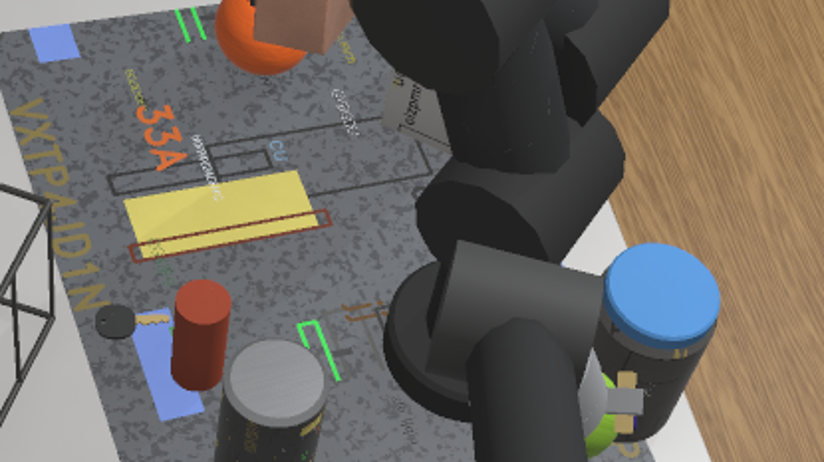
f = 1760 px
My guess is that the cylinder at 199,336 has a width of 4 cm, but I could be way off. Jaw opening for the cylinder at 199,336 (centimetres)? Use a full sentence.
The width across the cylinder at 199,336 works out to 3 cm.
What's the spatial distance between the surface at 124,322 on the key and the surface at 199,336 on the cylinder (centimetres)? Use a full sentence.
Measured point to point, the surface at 124,322 on the key and the surface at 199,336 on the cylinder are 10 cm apart.
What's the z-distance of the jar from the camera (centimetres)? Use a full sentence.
The range from the camera to the jar is 118 cm.
